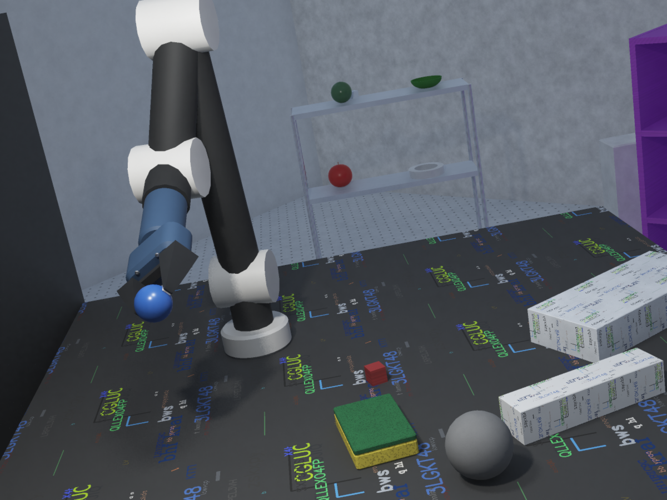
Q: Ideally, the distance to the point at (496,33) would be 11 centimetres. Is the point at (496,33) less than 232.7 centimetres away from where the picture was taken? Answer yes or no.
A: no
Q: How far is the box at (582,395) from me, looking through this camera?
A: 96.2 centimetres
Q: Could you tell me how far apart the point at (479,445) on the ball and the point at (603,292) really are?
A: 38.8 centimetres
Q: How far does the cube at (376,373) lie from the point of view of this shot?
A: 113.4 centimetres
